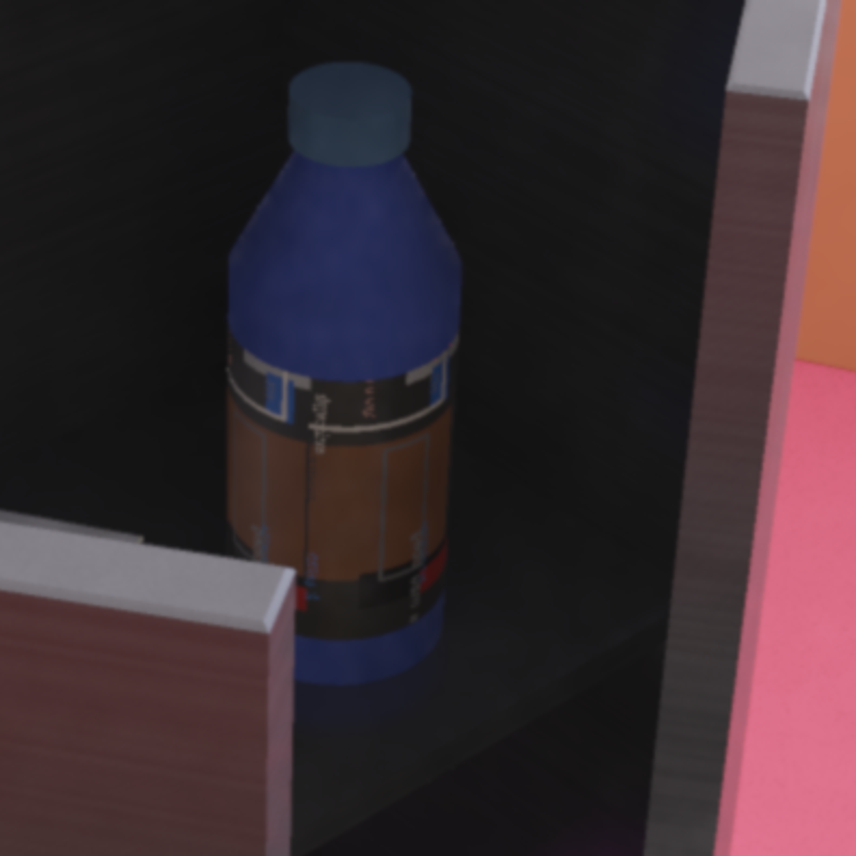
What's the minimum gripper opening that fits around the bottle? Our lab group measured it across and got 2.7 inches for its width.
2.7 inches wide.
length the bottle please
It's 7.8 inches long.
